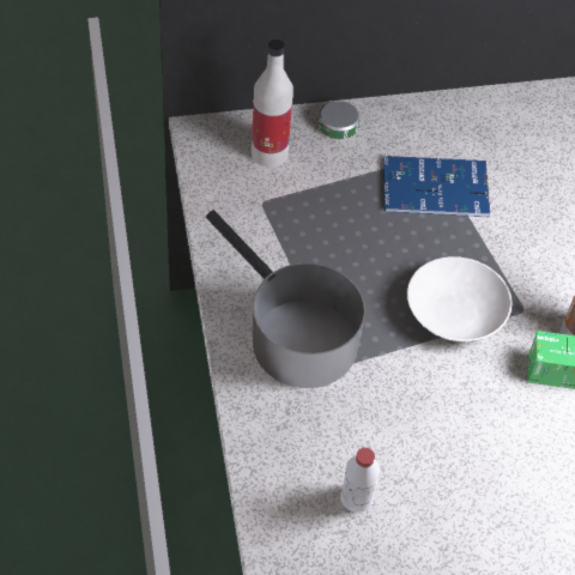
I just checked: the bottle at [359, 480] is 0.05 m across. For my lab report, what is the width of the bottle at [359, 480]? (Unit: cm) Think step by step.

Actual span ≈ 5.0 cm (from the question)
Answer: 5.0 cm
